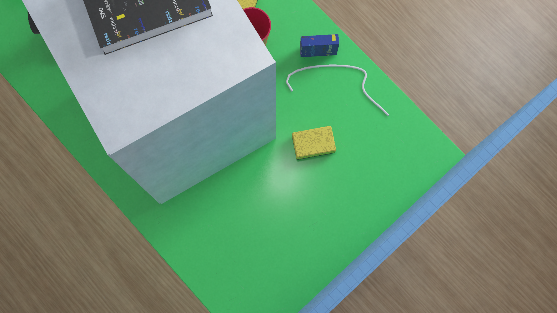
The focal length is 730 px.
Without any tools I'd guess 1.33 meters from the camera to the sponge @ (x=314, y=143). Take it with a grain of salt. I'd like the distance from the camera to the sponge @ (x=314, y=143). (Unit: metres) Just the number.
1.7
